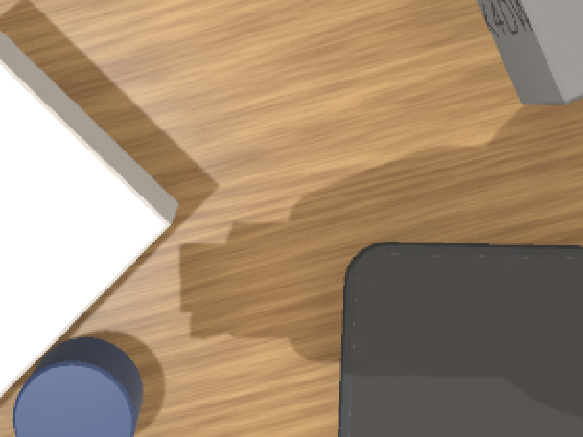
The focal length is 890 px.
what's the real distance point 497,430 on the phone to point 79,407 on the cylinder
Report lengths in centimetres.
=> 10.3 cm
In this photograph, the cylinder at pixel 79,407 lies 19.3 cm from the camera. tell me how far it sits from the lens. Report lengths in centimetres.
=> 19.3 cm
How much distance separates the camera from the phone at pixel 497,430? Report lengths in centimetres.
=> 21.5 cm
